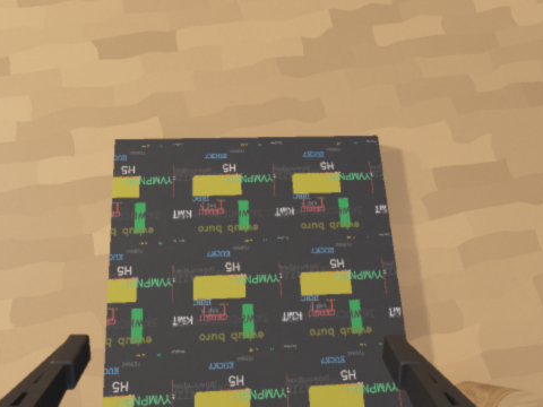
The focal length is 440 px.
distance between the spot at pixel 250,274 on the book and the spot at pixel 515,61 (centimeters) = 24.7
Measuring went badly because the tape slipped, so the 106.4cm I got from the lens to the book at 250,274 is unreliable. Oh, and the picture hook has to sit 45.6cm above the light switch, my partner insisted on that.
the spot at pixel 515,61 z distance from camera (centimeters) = 32.8
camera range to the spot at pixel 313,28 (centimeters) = 31.8
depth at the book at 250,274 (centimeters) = 25.1
